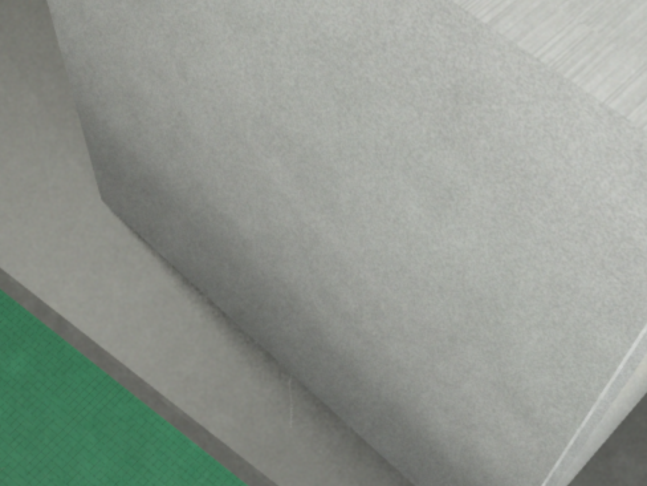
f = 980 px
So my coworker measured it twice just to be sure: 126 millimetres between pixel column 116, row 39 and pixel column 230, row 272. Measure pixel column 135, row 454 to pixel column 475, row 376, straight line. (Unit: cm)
96.7 cm

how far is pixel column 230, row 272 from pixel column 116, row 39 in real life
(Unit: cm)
12.6 cm

